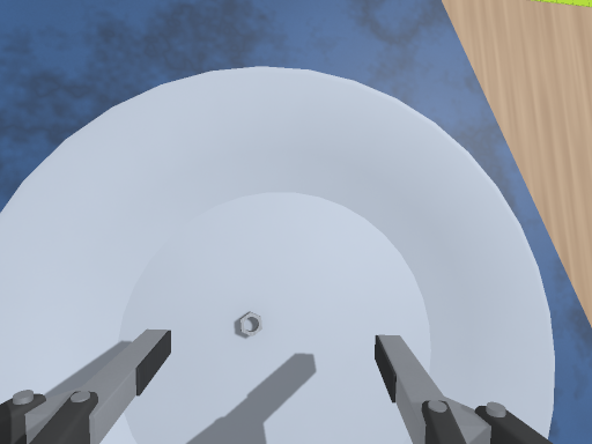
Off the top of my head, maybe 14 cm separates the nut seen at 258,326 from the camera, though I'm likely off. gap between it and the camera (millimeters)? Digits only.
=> 190
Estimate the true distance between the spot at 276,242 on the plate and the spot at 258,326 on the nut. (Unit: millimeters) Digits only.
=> 41
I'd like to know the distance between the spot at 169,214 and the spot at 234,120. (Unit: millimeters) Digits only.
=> 53
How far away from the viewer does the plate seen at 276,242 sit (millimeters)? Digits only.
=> 201
